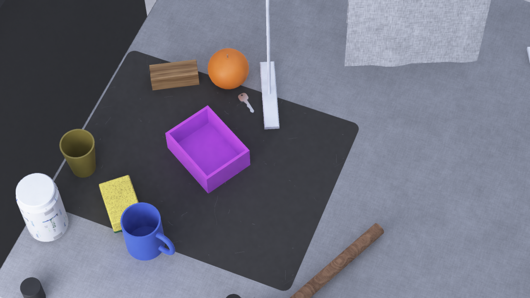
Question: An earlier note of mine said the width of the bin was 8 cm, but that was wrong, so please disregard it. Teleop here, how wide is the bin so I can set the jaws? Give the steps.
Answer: Distance ≈ 223.4 cm
Opposite edges: (183, 121), (232, 176)
Size in pixels = sqrt((232 - 183)^2 + (176 - 121)^2) = 74 px
Focal length ≈ 1150 px
Physical size = distance * size in pixels / focal length = 223.4 * 74 / 1150 = 14.4 cm
